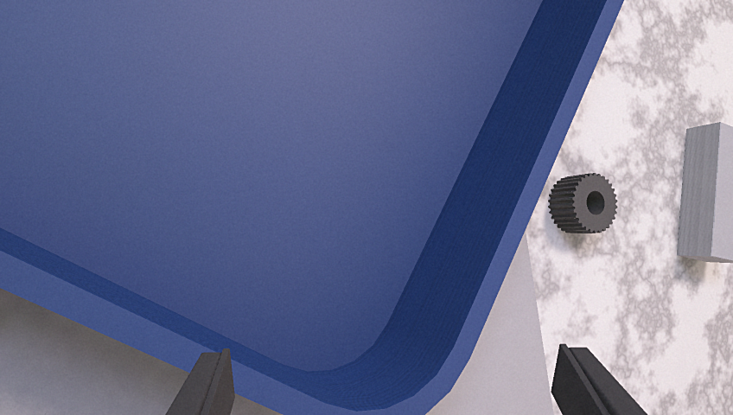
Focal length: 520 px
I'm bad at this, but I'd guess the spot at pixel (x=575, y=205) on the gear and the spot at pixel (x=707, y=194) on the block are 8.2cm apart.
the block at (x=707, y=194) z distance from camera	28.6cm
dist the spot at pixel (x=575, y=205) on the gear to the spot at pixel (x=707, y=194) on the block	9.7cm
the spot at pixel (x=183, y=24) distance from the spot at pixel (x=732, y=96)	32.4cm
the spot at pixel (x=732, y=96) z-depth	32.4cm
